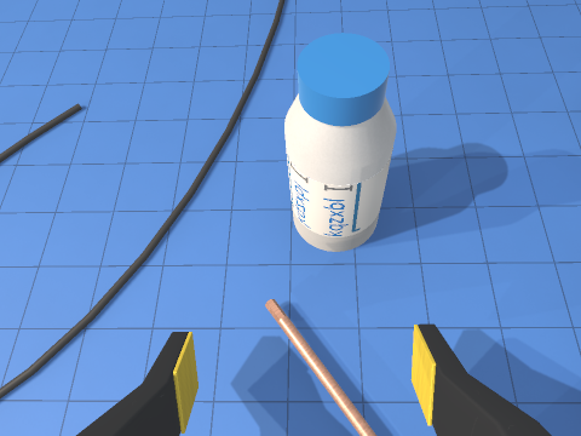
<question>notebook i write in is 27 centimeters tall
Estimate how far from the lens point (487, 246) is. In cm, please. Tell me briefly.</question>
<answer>Approximately 22 centimeters.</answer>
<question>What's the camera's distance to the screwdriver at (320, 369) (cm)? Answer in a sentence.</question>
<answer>It's about 19 centimeters away.</answer>
